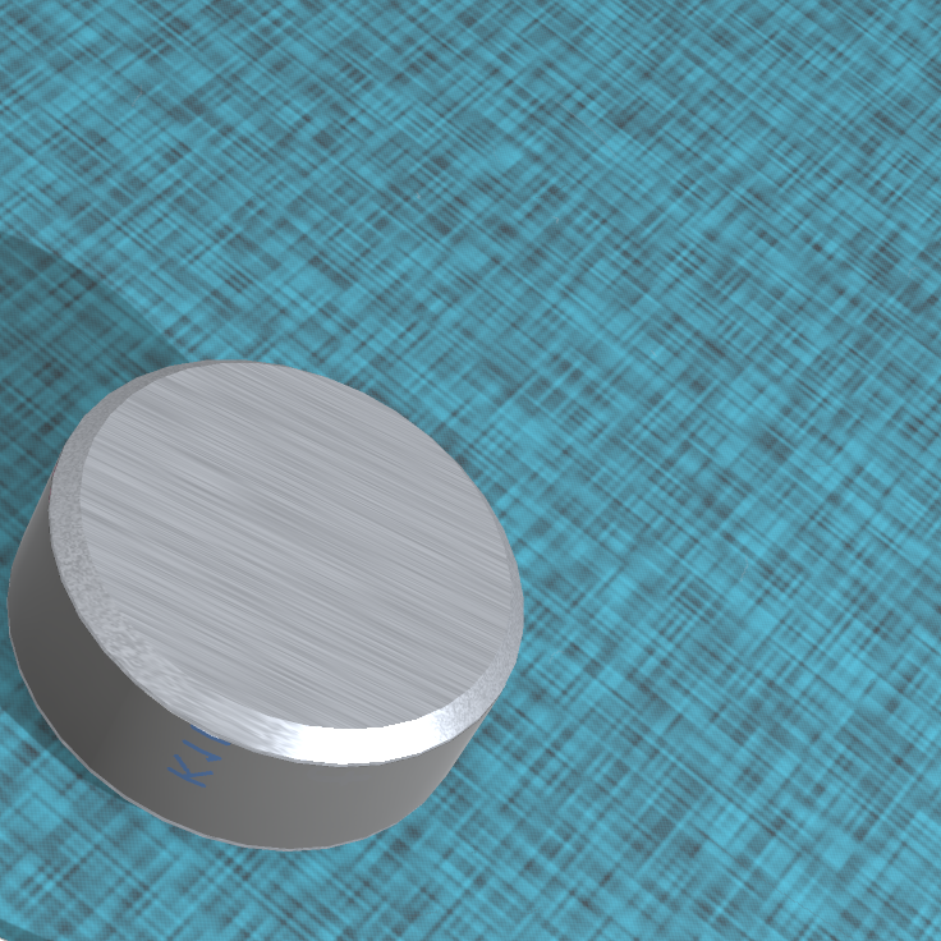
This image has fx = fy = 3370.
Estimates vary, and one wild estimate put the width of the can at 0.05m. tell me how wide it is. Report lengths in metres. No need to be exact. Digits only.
0.08
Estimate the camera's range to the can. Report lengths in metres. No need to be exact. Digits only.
0.56
